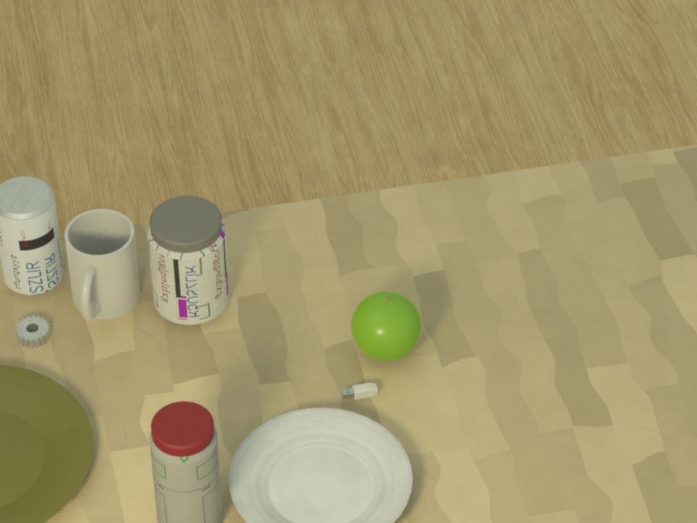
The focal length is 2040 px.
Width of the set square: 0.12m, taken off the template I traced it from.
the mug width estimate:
0.07m
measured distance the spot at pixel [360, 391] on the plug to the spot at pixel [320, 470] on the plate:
0.11m
